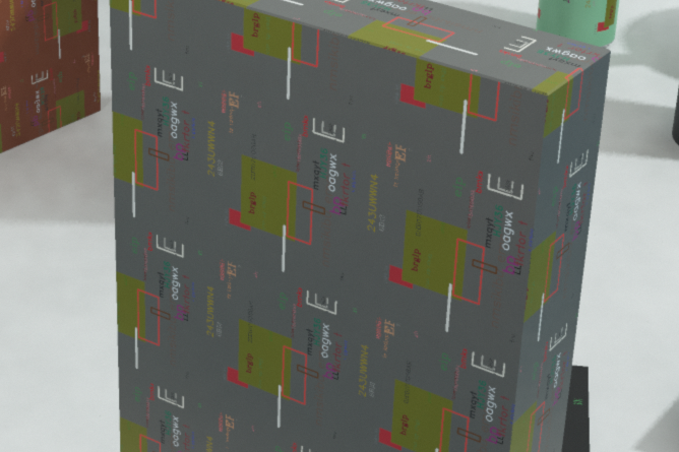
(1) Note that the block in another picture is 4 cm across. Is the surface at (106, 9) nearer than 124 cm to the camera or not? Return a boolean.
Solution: False
